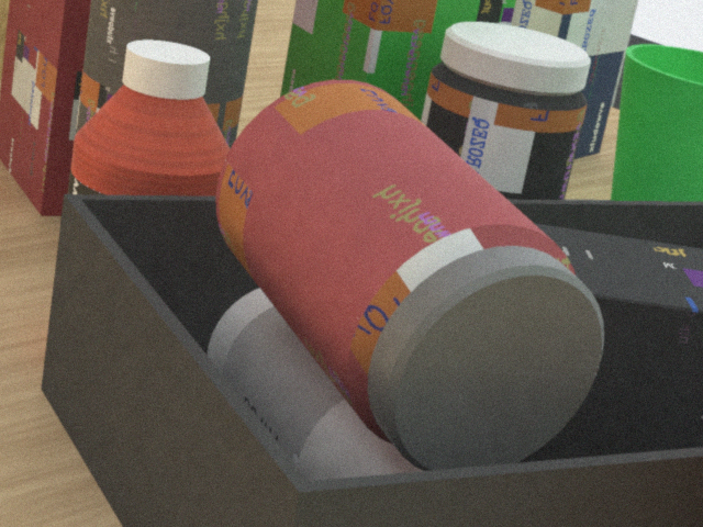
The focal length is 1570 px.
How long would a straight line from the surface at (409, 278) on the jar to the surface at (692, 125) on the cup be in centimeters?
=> approx. 40.8 cm
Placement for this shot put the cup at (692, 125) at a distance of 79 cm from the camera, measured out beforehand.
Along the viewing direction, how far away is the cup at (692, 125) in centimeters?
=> 79 cm
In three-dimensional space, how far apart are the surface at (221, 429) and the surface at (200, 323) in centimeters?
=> approx. 16.2 cm
